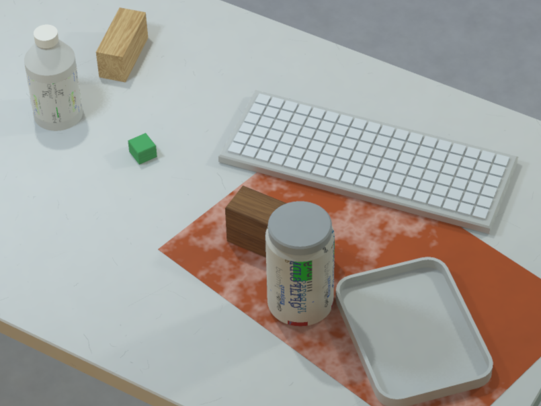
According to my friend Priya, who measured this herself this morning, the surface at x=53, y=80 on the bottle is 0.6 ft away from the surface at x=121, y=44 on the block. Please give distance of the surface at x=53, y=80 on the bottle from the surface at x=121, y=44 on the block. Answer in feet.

Straight line: 0.6 ft.

